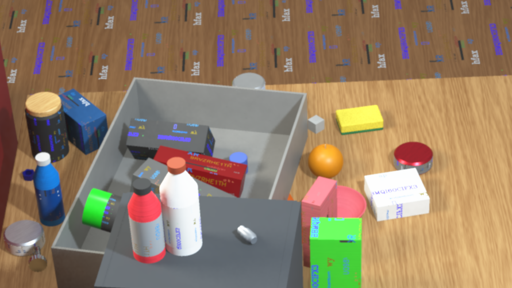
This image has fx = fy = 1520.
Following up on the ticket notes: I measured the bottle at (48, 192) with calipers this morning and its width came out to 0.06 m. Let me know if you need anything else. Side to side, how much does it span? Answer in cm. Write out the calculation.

Real span = 6.0 cm (your figure)
No estimate is needed, so the answer is 6.0 cm.
